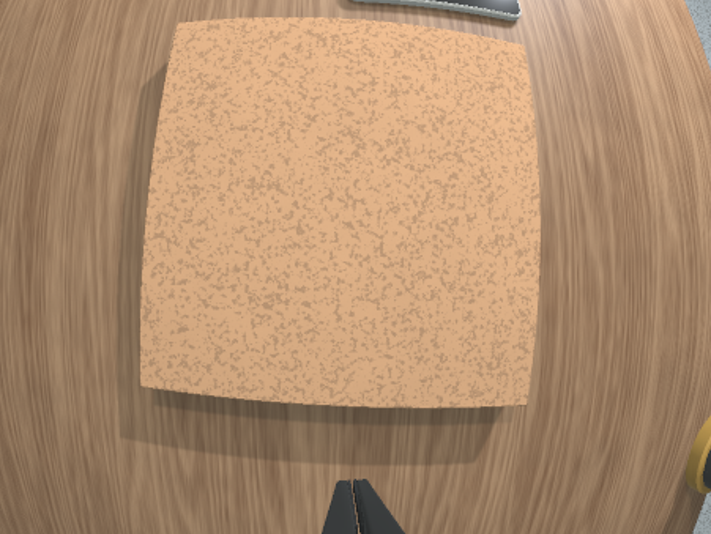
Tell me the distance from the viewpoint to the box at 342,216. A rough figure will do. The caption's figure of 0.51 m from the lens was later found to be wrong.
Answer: The depth is 0.22 m.
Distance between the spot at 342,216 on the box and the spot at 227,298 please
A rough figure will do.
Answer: It comes to 0.08 m.
